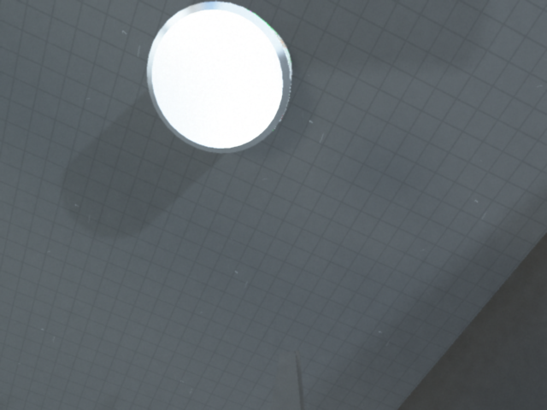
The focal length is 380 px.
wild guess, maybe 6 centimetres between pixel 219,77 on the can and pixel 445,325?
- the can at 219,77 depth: 19 centimetres
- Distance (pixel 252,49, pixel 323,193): 17 centimetres
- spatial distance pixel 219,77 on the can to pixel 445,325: 32 centimetres
